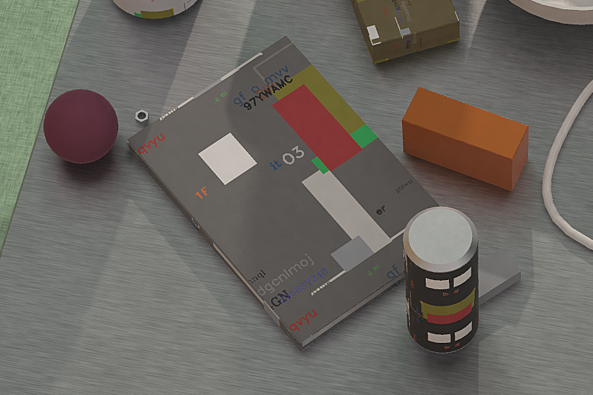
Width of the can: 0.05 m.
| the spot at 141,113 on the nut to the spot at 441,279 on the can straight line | 0.32 m |
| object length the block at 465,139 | 0.09 m |
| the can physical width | 0.05 m |
